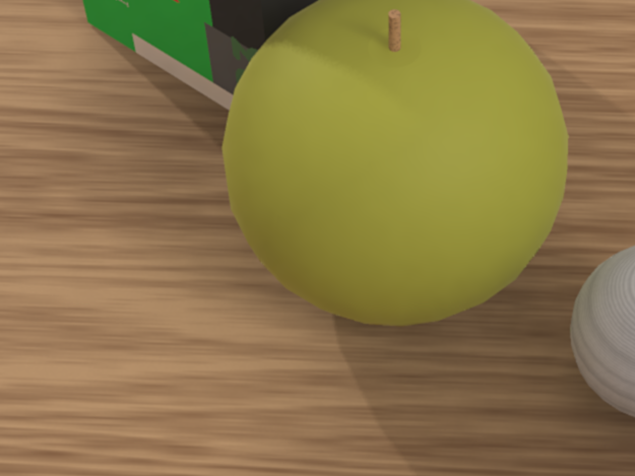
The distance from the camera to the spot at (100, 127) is 417 mm.
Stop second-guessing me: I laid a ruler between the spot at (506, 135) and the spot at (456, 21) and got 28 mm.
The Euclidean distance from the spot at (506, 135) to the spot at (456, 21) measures 28 mm.
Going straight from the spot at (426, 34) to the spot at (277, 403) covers 93 mm.
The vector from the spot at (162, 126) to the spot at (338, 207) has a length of 102 mm.
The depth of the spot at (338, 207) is 324 mm.
